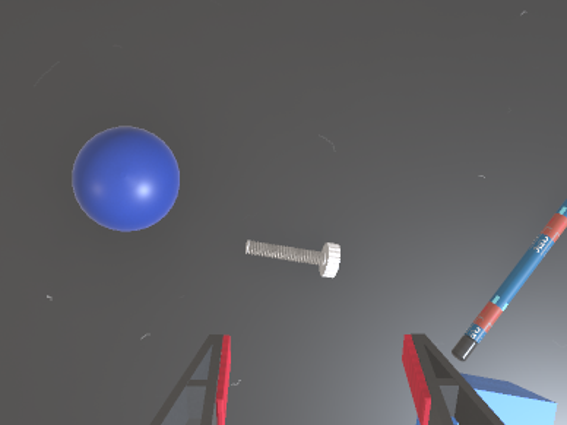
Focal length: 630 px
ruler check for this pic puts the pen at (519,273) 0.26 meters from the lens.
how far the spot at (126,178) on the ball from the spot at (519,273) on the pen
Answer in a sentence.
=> A string stretched from the spot at (126,178) on the ball to the spot at (519,273) on the pen would measure 0.162 meters.
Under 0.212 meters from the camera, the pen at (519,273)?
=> No.
